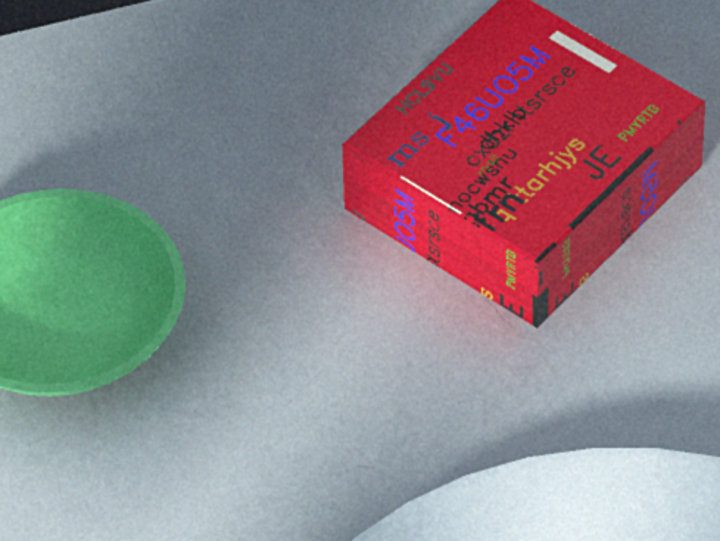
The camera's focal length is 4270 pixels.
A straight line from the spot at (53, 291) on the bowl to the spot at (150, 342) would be 0.05 m long.
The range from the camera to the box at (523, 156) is 1.26 m.
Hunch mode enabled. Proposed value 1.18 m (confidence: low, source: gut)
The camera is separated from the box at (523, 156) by 1.26 m.
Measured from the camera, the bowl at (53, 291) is 1.27 m away.
